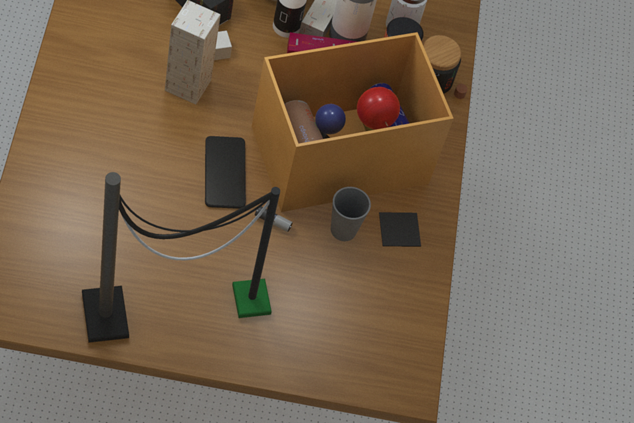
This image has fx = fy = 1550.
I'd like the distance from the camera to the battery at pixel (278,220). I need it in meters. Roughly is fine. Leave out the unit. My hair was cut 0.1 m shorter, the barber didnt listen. 2.9
